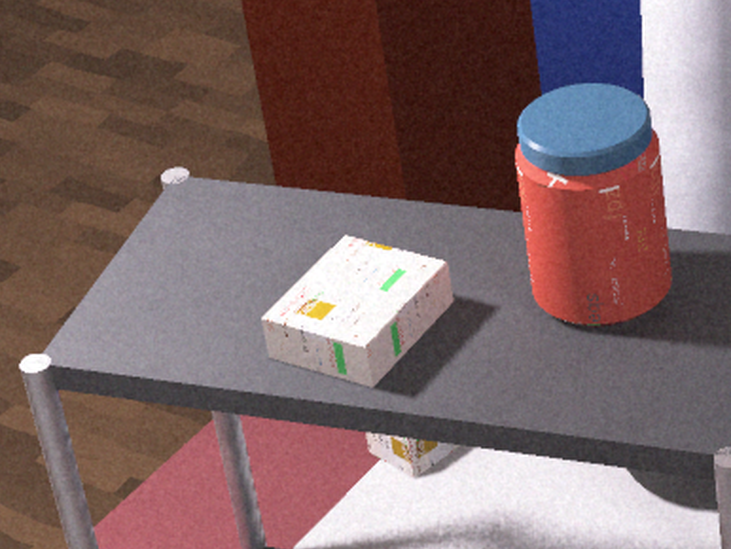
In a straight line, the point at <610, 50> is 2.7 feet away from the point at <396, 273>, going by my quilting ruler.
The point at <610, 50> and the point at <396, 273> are 2.7 feet apart.
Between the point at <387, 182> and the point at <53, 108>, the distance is 3.4 feet.
